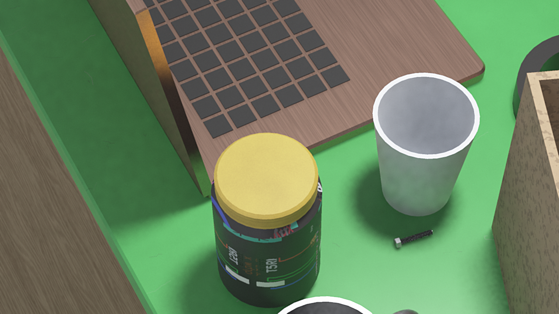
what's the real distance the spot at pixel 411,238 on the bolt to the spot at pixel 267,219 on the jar 15.1 cm
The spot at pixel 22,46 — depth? 100.4 cm
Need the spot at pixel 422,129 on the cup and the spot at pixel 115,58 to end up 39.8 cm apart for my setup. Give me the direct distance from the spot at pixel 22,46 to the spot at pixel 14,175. 107.6 cm
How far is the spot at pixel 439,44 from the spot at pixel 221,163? 25.3 cm
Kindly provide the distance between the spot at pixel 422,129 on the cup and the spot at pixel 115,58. 24.2 cm
